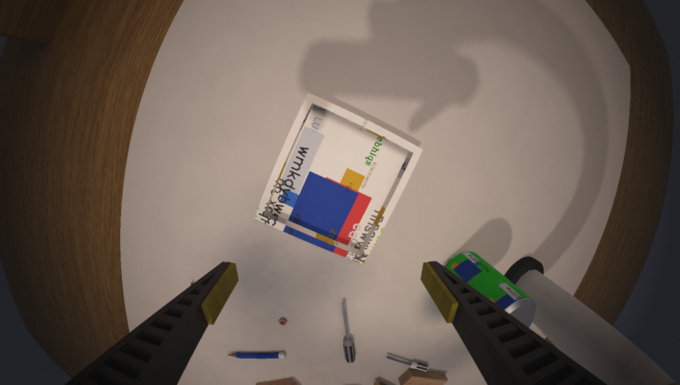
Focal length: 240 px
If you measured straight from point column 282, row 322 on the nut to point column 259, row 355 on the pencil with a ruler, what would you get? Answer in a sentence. The distance is about 8.1 cm.
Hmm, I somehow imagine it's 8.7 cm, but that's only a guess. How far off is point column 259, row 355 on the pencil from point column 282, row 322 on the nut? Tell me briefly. Around 8.1 cm, point to point.
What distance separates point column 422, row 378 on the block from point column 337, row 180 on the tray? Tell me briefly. Somewhere around 34.9 cm.
